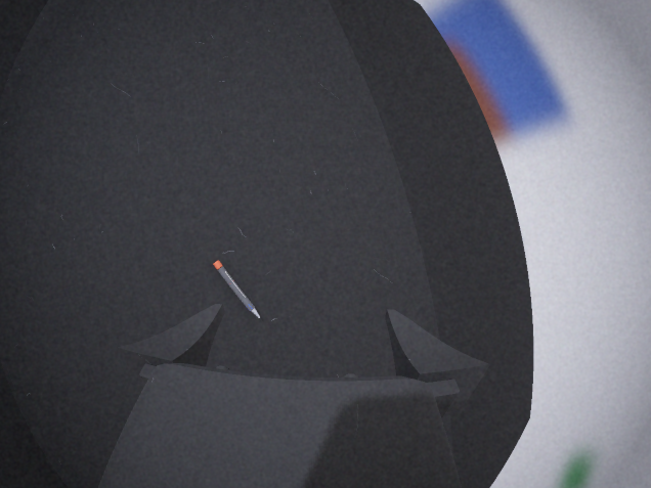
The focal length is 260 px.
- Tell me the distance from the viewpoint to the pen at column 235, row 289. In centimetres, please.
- 28.2 cm
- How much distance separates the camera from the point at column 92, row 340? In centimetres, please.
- 18.8 cm
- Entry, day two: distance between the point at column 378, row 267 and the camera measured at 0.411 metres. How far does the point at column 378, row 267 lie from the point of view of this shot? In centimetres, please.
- 41.1 cm
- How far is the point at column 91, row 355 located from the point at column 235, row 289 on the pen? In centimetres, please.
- 19.3 cm
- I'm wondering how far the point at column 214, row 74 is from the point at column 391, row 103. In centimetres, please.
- 207.7 cm
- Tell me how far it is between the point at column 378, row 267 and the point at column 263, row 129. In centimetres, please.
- 27.4 cm
